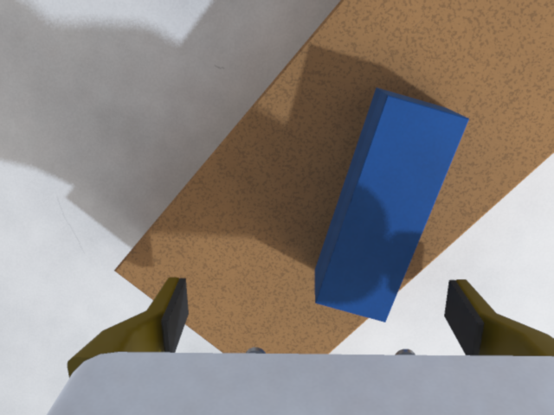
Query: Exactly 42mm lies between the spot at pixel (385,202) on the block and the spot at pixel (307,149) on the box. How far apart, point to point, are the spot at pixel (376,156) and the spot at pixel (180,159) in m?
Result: 0.115
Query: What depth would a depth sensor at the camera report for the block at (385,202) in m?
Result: 0.169
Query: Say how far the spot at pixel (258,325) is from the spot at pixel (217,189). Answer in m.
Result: 0.068
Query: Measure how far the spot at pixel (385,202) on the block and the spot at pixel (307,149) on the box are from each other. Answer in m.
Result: 0.042
